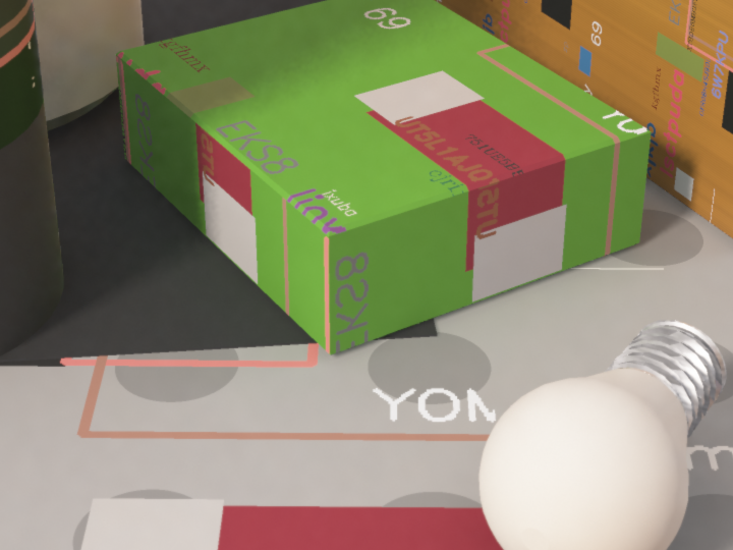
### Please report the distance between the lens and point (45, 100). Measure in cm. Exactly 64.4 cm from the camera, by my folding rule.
64.4 cm

